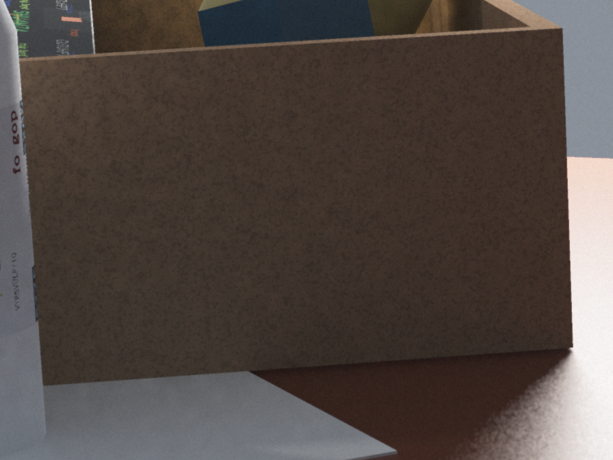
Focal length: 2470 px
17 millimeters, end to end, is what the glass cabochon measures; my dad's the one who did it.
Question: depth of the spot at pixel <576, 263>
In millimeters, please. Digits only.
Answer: 1076

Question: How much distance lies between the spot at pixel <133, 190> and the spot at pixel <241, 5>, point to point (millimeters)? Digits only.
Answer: 101

